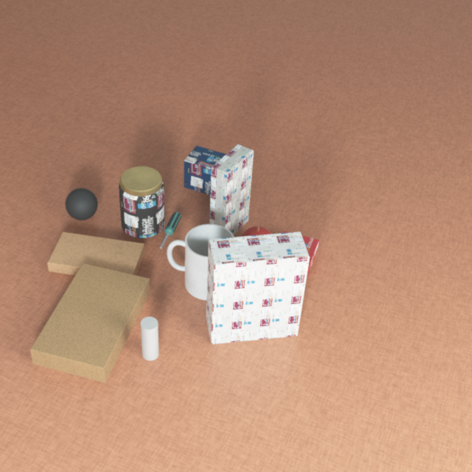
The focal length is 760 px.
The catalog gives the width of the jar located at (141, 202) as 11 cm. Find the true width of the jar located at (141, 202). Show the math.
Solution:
Real span = 11.0 cm, as given
There's nothing to calculate: the width is 11.0 cm.
